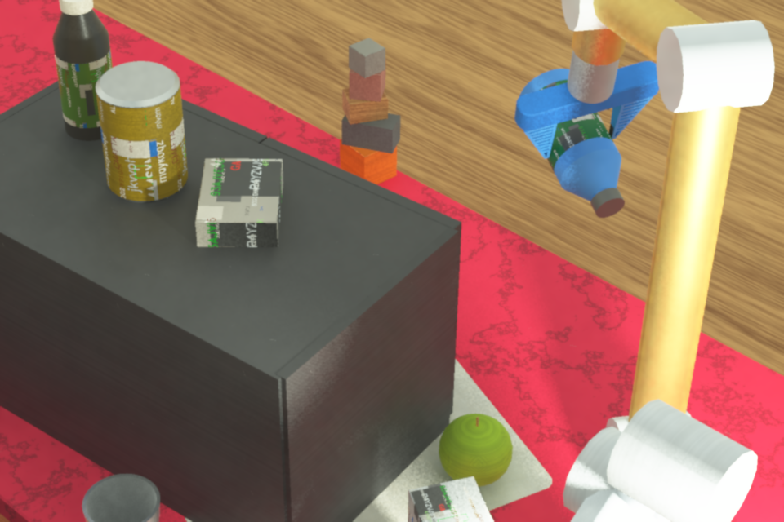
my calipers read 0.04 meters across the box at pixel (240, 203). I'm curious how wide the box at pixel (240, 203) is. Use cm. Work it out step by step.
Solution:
Real size ~ 4.0 cm (from the question)
There's nothing to calculate: the width is 4.0 cm.
